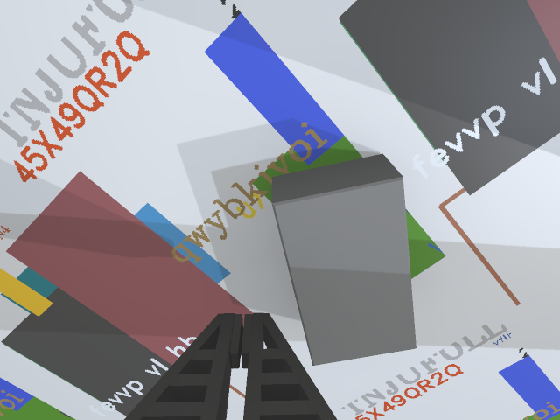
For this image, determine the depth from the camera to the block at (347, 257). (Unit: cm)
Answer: 10.9
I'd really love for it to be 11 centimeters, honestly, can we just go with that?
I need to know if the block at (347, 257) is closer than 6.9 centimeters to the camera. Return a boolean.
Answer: False
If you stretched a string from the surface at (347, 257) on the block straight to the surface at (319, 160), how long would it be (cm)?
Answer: 3.2
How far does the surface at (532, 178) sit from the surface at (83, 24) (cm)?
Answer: 14.4
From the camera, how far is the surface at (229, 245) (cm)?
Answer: 13.2
